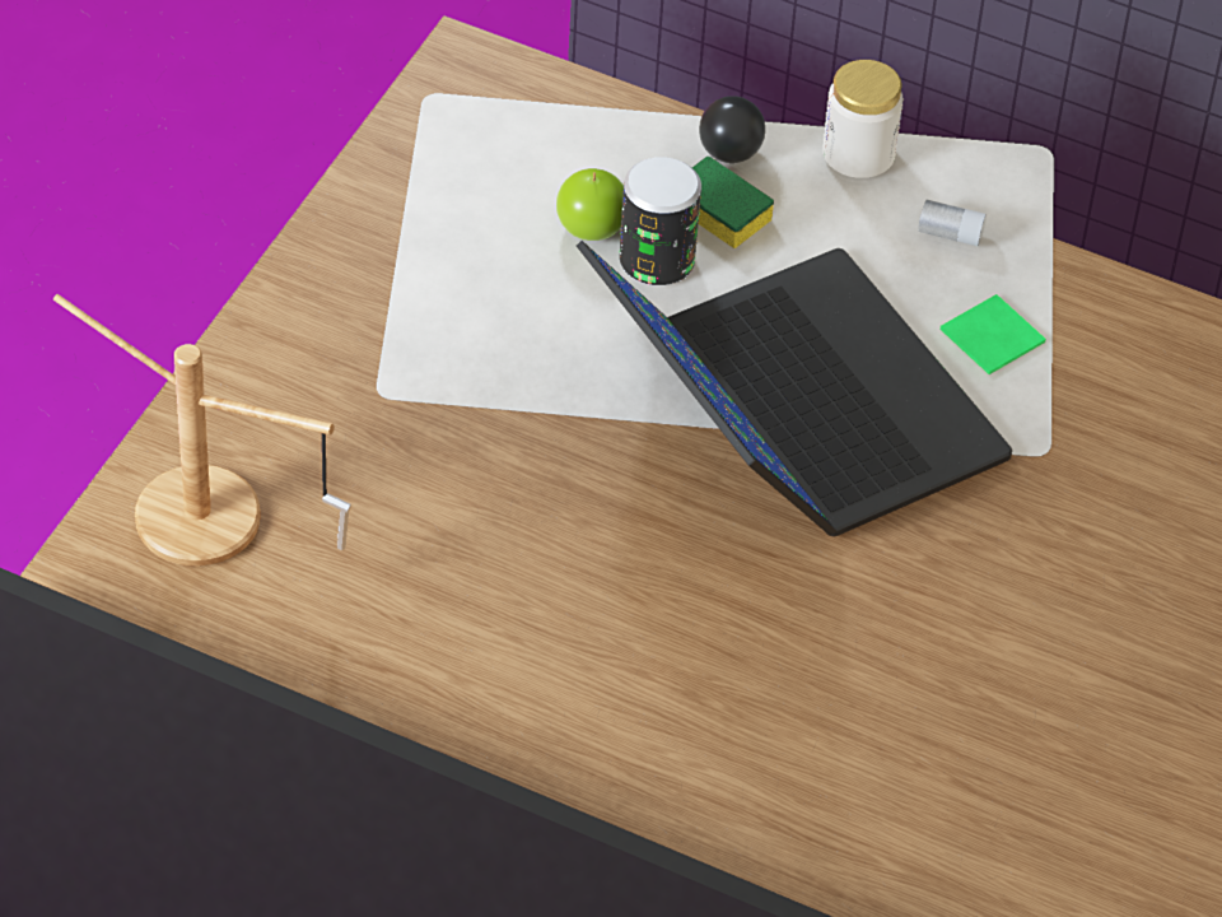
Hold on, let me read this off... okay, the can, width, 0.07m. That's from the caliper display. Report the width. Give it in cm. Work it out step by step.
True size ≈ 7.0 cm, as given
So the width is 7.0 cm.
